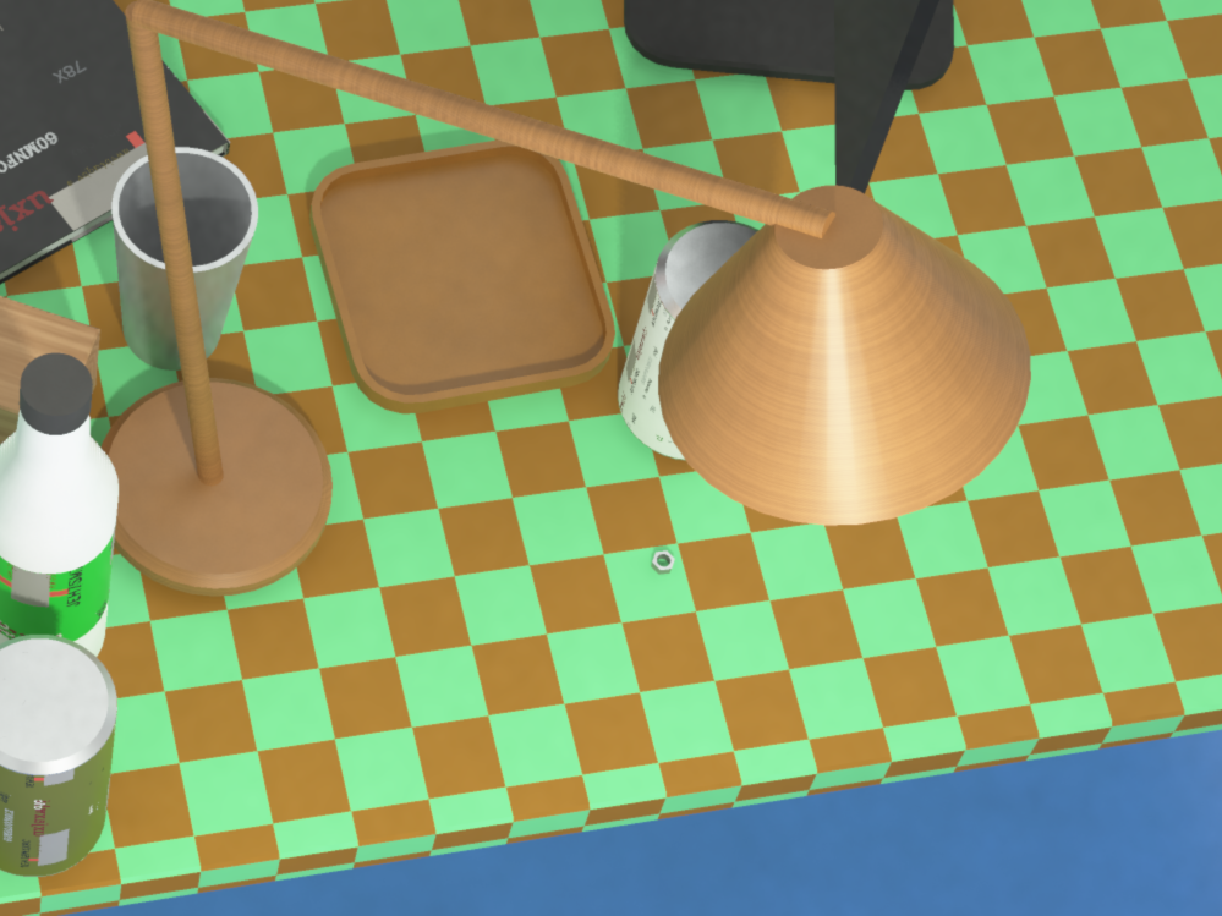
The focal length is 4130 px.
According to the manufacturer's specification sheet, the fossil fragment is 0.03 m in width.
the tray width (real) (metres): 0.13
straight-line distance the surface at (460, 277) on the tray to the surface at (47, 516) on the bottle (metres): 0.33
